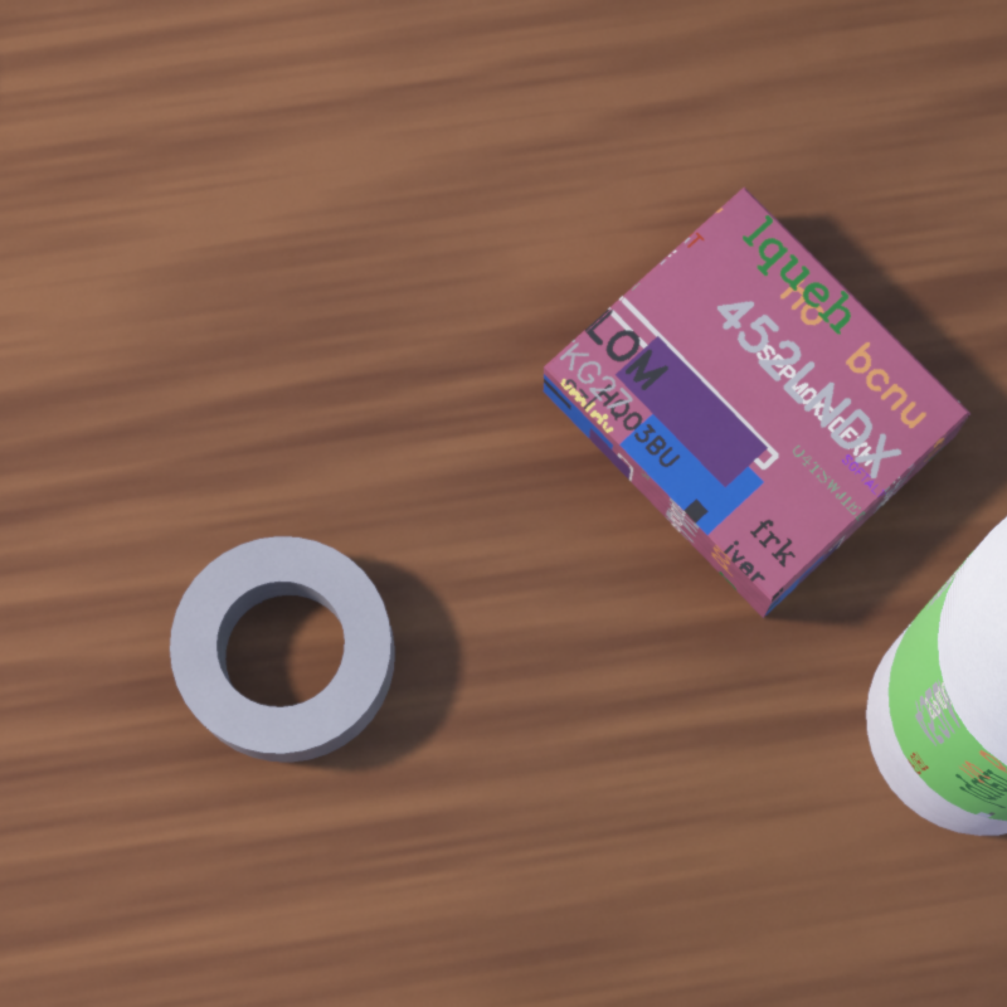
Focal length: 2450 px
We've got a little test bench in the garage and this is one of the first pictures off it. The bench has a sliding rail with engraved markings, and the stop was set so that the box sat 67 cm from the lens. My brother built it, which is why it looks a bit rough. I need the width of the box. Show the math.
Distance from the camera ~ 67.0 cm, as given
Opposite edges: (639, 281), (868, 517)
Size in the image = sqrt((868 - 639)**2 + (517 - 281)**2) = 329 px
Real size = distance from the camera * size in the image / focal length = 67.0 * 329 / 2450 = 9.0 cm
